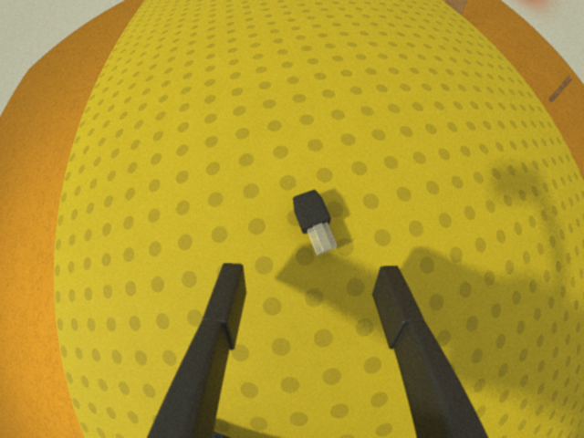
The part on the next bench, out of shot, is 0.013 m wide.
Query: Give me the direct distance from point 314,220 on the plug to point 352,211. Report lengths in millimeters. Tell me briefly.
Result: Around 30 millimetres, point to point.
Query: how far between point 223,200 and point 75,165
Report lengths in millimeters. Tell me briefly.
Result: Close to 185 millimetres.
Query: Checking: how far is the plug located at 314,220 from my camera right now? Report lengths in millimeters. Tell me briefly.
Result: The camera is 133 millimetres from the plug located at 314,220.
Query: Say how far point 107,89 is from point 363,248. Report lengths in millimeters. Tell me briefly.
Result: About 333 millimetres apart.
